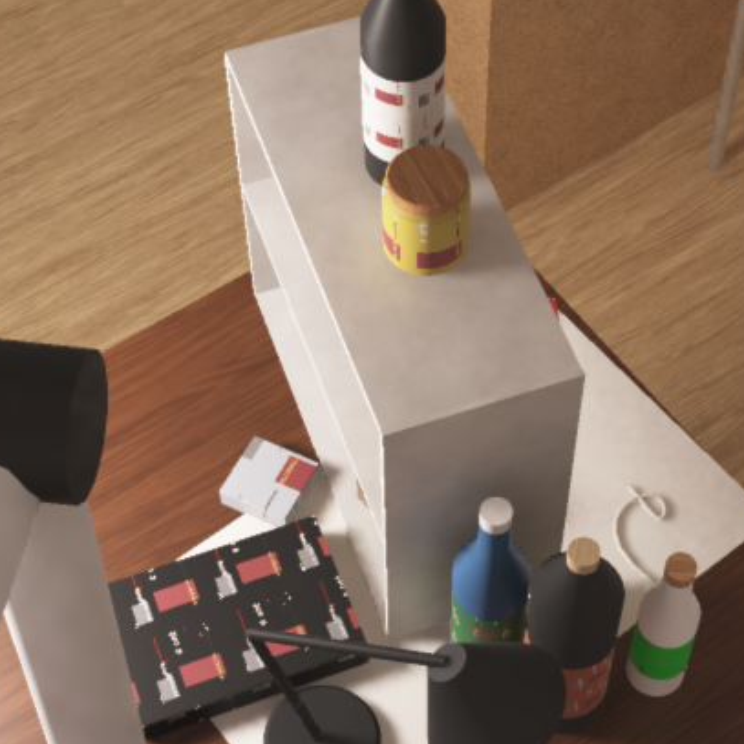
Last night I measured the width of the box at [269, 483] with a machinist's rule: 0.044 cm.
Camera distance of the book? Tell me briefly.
195 cm or so.
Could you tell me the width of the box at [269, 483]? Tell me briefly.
0.044 cm can't be right. It looks like about 8 cm.
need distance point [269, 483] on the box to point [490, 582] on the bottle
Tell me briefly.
Roughly 37 cm in a straight line.
